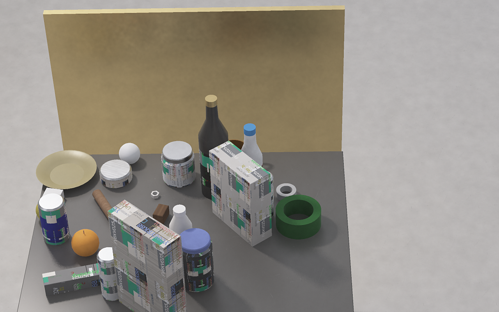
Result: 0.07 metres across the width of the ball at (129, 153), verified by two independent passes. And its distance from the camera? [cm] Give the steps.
Physical span ≈ 7.0 cm (your figure)
Endpoints: (120, 148), (139, 157)
Span in pixels = √((139 − 120)² + (157 − 148)²) = 21 px
Focal length ≈ 1310 px
Distance = focal length × physical span ÷ span in pixels = 1310 × 7.0 ÷ 21 = 436.7 cm
